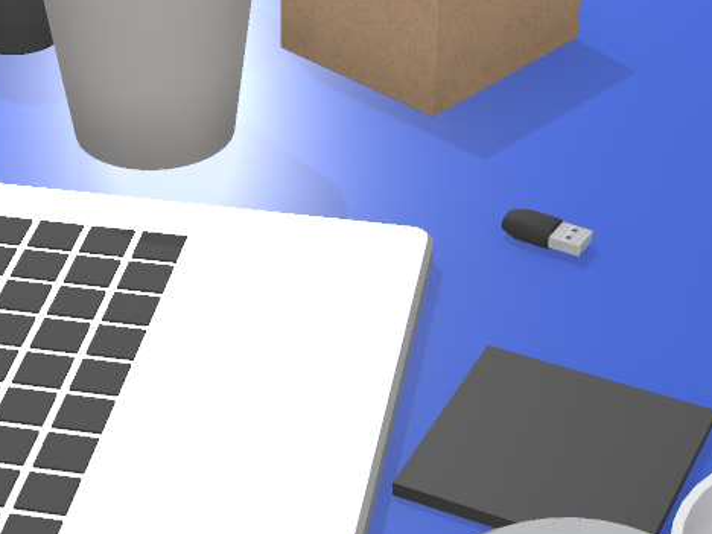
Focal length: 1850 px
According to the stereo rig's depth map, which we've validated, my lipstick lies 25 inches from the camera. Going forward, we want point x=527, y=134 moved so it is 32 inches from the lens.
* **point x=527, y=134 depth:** 29.1 inches
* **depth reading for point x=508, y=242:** 26.6 inches
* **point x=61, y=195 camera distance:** 26.6 inches
